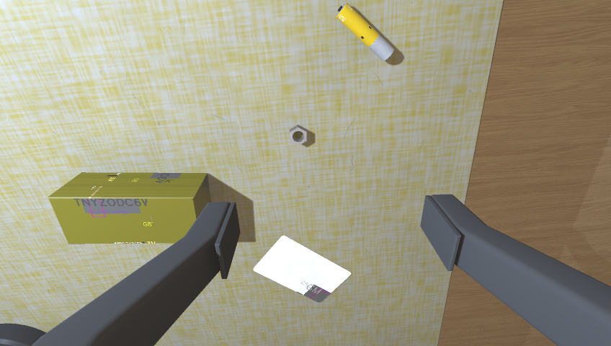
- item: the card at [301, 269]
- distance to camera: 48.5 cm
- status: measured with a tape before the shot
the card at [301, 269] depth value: 48.5 cm.
